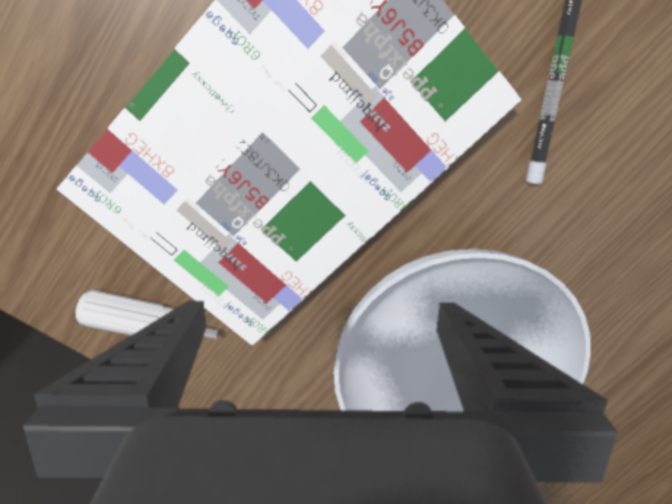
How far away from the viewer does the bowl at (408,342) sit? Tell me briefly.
The camera sees the bowl at (408,342) at a depth of 380mm.
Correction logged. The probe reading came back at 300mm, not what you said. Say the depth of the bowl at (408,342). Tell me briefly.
The bowl at (408,342) sits 300mm from the camera.
